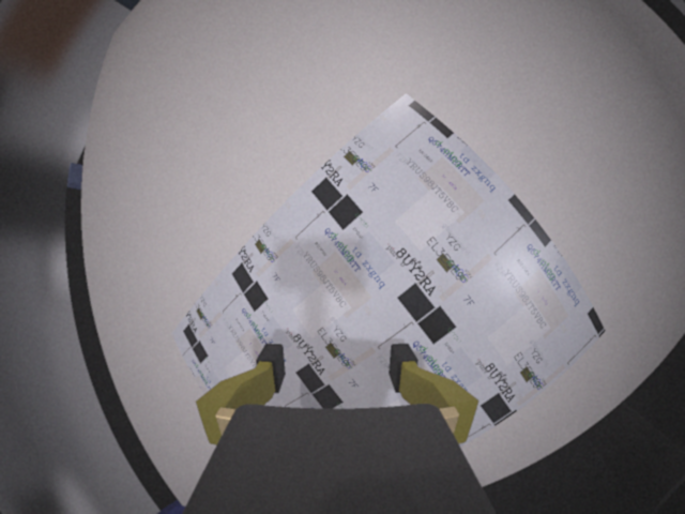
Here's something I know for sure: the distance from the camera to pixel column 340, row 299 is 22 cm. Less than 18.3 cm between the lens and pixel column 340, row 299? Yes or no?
No
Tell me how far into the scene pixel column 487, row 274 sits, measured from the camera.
The camera is 18.2 cm from pixel column 487, row 274.
